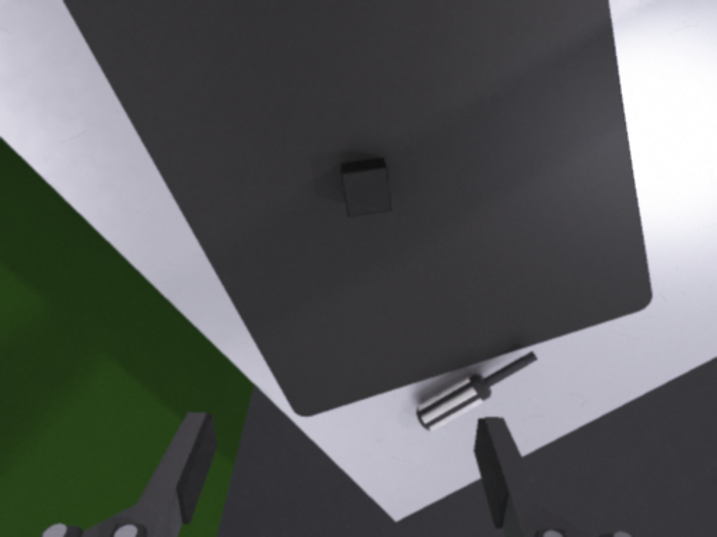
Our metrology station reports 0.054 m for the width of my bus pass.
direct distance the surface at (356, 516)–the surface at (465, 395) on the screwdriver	1.432 m.
